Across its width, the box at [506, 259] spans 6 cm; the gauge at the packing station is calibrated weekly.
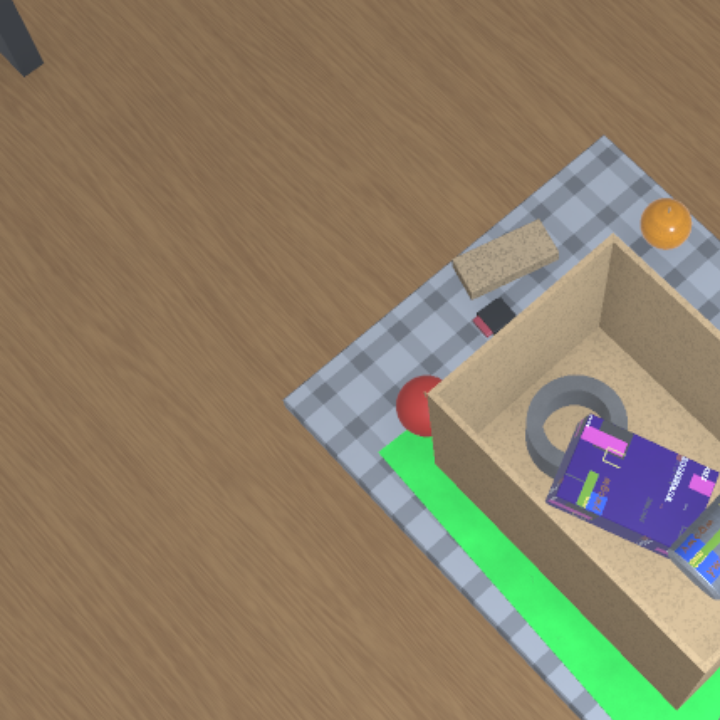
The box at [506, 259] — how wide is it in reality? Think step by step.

Actual size: about 6.0 cm, as given
So the width is 6.0 cm.
